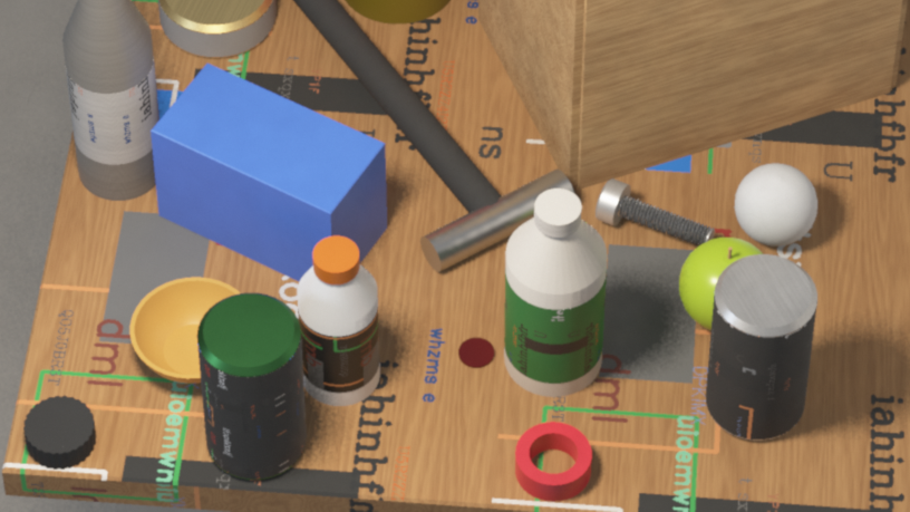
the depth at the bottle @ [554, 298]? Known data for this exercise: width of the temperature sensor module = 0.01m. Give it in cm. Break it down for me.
True size ≈ 6.4 cm
Edges: (506, 291), (605, 293)
Apparent size = √((605 - 506)² + (293 - 291)²) = 99 px
Focal length ≈ 3620 px
Depth = focal length · true size / apparent size = 3620 · 6.4 / 99 = 234.0 cm
